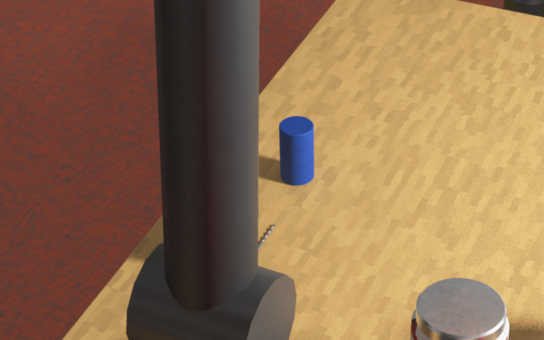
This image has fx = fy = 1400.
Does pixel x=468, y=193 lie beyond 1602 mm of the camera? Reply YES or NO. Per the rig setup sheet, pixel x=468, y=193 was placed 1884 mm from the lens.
YES.

